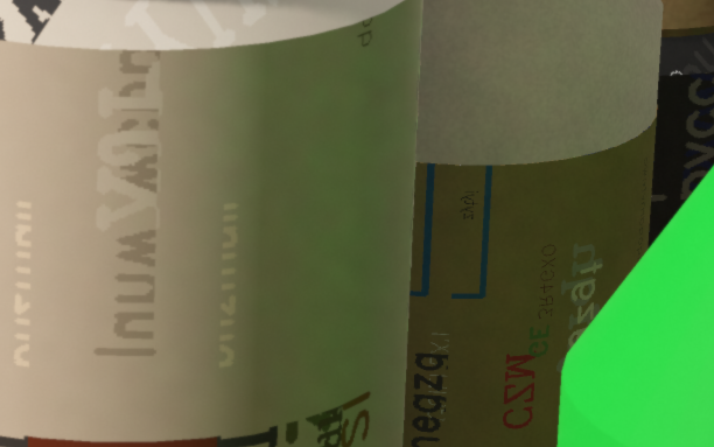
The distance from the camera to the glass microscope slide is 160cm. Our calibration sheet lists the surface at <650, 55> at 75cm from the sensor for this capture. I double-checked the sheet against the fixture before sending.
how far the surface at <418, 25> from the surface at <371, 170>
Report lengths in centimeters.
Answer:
It comes to 2.6cm.
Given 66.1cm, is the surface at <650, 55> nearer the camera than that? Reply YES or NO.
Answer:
NO
